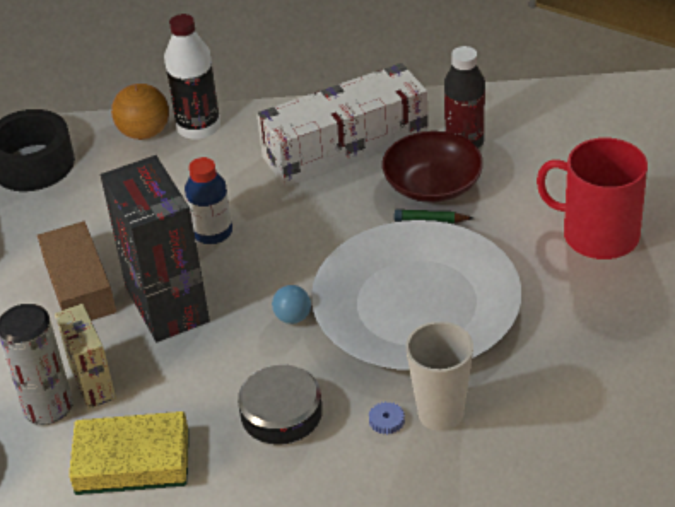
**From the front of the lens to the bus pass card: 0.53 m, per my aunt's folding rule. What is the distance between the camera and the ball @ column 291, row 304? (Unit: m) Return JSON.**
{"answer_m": 1.59}

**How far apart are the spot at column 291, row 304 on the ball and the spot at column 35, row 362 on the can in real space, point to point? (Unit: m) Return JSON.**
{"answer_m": 0.28}

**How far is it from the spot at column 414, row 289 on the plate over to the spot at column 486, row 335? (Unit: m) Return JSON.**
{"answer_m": 0.11}

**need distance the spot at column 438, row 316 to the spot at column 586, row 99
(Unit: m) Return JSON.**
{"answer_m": 0.43}

